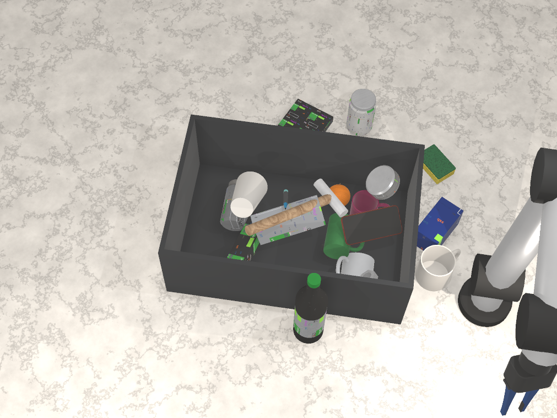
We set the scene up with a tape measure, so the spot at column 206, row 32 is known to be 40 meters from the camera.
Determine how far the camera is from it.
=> Roughly 2.71 meters. The 40 meters figure must have the wrong number or unit.
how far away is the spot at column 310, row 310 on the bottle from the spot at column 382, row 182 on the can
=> 0.41 meters
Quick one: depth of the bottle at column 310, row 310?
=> 2.06 meters
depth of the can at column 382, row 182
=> 2.27 meters
